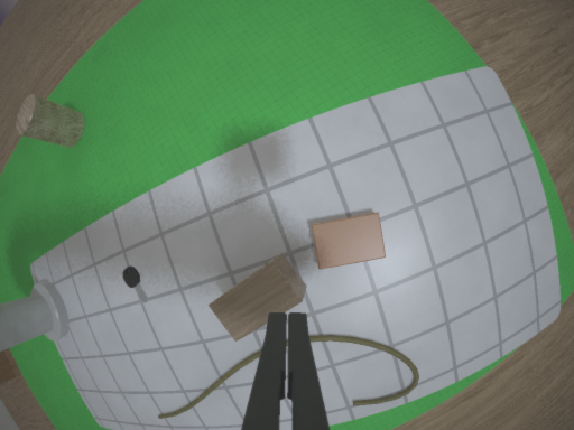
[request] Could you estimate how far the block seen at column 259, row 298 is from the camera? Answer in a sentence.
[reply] The block seen at column 259, row 298 sits about 7.3 inches away.
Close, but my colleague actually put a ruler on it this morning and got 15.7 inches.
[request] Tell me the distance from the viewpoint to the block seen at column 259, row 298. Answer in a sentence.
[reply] The stated value is 15.7 inches.
